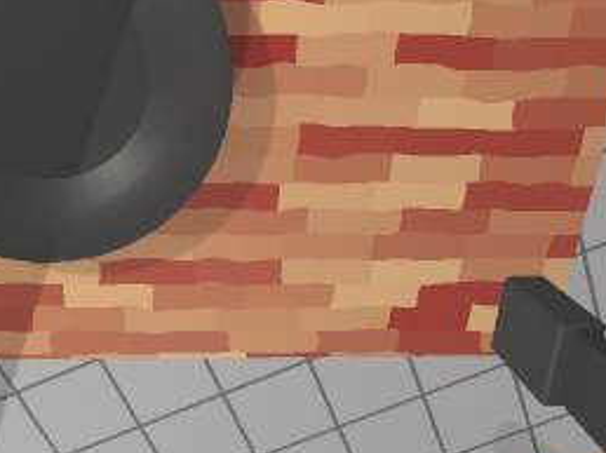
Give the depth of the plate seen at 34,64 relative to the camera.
222 millimetres
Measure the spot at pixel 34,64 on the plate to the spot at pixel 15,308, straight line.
128 millimetres
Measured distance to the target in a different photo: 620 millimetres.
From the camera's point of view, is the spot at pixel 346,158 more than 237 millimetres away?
yes
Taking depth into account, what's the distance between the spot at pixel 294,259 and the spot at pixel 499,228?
105 millimetres
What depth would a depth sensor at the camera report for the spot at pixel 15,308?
269 millimetres
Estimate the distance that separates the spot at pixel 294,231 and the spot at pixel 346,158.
44 millimetres
